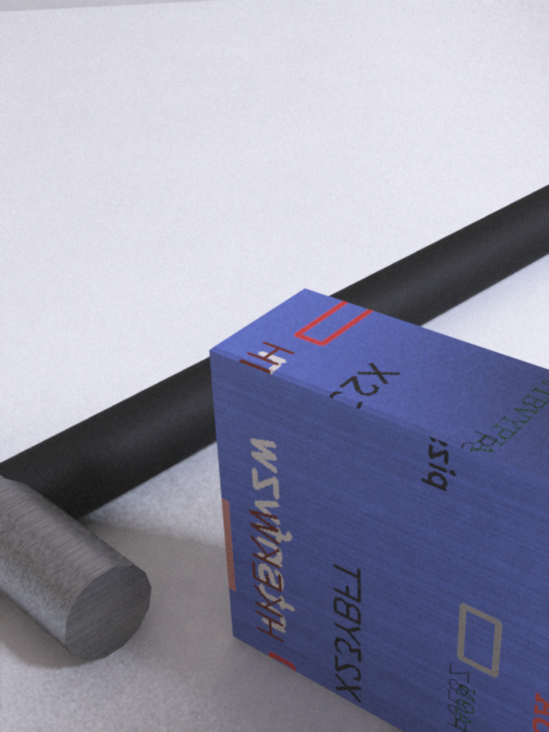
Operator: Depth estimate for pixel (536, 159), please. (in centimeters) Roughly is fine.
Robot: 57
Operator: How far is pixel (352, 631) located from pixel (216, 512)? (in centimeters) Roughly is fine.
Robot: 9
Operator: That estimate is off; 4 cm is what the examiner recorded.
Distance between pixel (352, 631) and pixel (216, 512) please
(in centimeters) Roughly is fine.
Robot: 4
